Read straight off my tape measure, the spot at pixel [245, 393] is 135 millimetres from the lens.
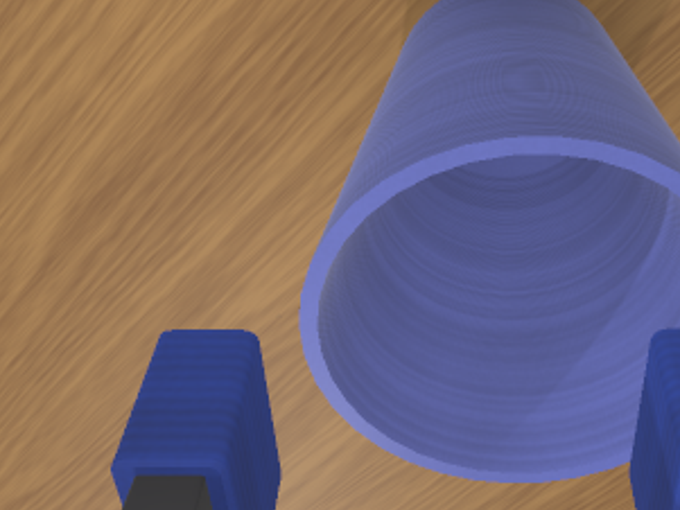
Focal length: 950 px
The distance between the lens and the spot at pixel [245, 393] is 135 millimetres.
